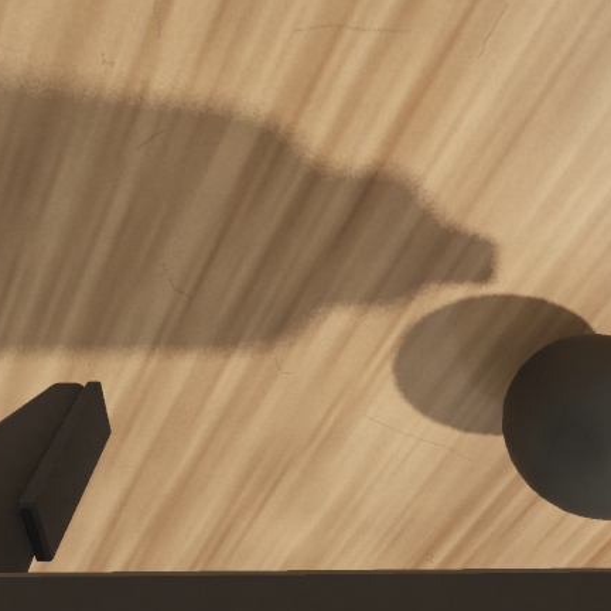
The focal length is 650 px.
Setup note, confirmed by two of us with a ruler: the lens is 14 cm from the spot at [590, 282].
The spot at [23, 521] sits 8 cm from the camera.
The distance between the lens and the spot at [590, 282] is 14 cm.
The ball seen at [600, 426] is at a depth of 12 cm.
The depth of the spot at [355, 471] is 17 cm.
